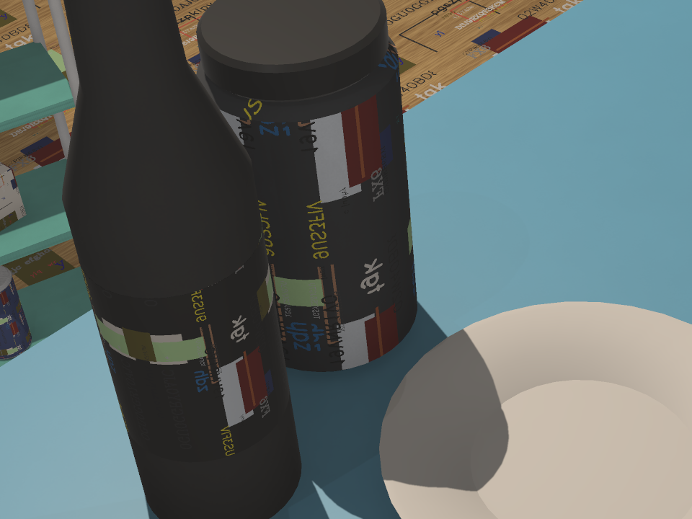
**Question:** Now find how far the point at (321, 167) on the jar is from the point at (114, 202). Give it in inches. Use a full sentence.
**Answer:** Measured in 3D, the distance from the point at (321, 167) on the jar to the point at (114, 202) is 3.9 inches.

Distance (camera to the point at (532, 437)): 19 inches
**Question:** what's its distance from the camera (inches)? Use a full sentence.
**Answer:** The range from the camera to the point at (532, 437) is 19 inches.

